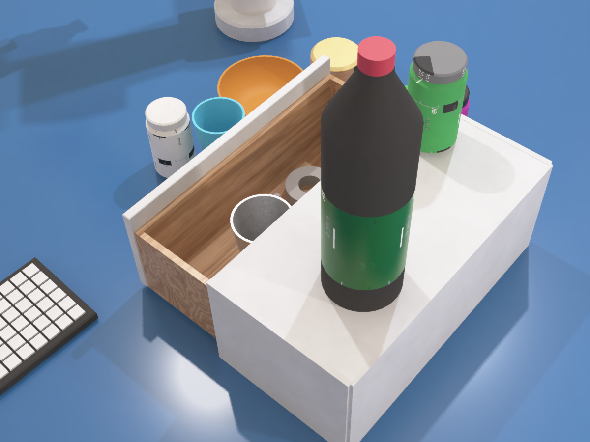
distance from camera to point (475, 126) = 105.6 centimetres
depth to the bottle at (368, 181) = 73.1 centimetres
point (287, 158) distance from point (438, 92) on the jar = 30.4 centimetres
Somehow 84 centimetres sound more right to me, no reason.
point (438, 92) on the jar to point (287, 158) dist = 30.4 centimetres
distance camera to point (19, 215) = 118.6 centimetres
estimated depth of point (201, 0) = 148.5 centimetres
